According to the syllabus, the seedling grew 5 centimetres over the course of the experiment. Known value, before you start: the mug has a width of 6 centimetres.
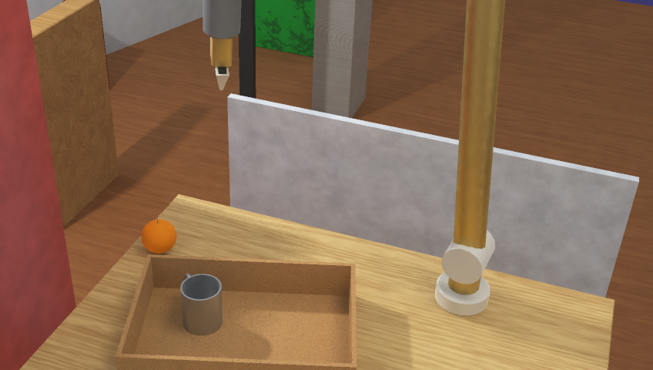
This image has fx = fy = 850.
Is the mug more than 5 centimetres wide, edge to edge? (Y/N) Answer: Y.
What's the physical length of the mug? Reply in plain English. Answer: The overall length of the mug works out to 9 centimetres.
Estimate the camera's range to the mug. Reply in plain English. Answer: Seen from the camera, the mug lies at a depth of 128 centimetres.
